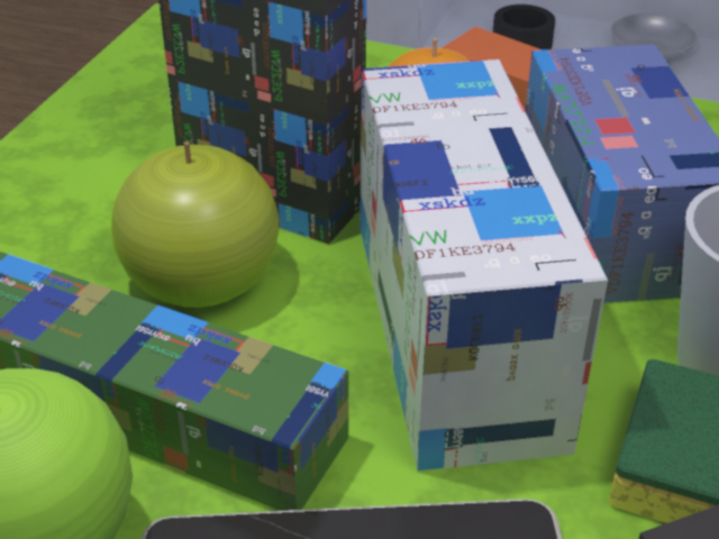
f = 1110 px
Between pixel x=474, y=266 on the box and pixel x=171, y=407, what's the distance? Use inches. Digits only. 5
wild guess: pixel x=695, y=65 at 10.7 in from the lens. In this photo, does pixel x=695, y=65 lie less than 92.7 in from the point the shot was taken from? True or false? true
